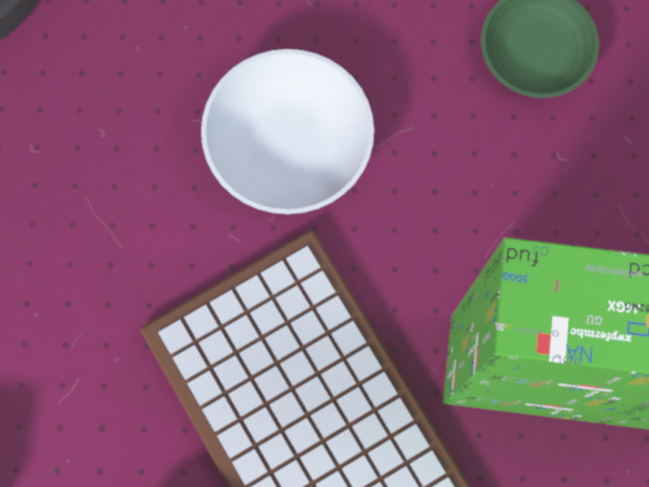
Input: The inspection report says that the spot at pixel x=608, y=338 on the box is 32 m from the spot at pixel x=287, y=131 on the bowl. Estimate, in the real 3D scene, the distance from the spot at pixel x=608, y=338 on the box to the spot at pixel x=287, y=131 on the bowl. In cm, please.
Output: I think there's been a mix-up: it looks like 32 cm, not 32 m.
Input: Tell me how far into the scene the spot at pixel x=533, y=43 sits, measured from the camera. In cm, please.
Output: Roughly 88 cm.
